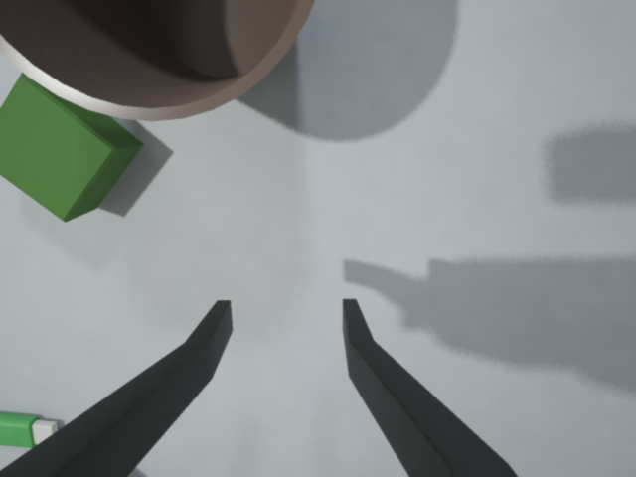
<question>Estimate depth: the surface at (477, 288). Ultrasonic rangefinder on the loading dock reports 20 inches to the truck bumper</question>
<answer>Looks like 7.8 inches.</answer>
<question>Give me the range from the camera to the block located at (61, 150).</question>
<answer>I'd estimate 5.9 inches.</answer>
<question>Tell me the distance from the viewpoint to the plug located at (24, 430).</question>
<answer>Close to 8.6 inches.</answer>
